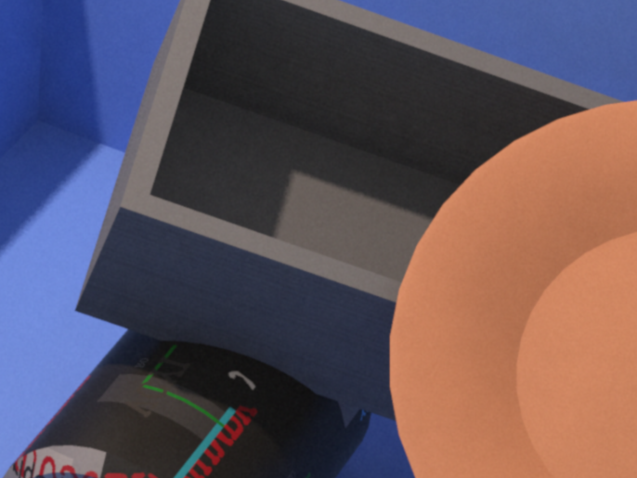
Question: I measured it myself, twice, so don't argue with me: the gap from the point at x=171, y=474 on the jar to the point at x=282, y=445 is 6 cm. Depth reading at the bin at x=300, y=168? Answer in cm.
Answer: 133

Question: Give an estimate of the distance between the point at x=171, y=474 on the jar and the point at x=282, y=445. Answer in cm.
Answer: 6

